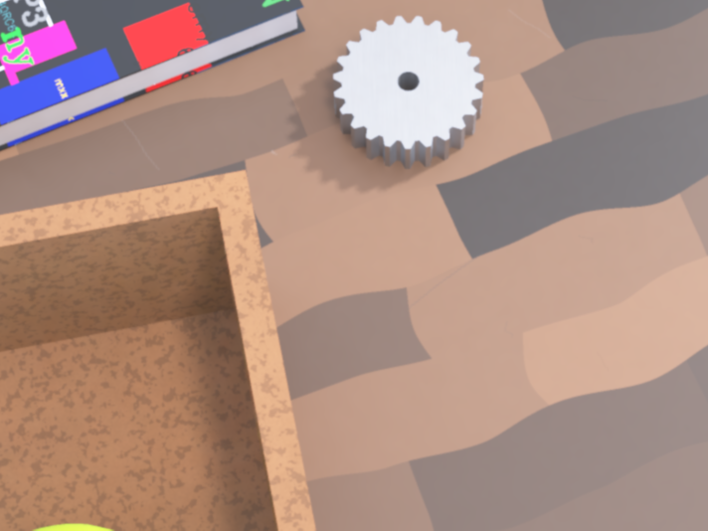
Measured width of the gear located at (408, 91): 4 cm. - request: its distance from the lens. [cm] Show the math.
True size = 4.0 cm (as stated)
Endpoints: (334, 92), (481, 92)
Apparent size = 481 − 334 = 147 px
Focal length ≈ 2260 px
Depth = focal length × true size / apparent size = 2260 × 4.0 / 147 = 61.5 cm
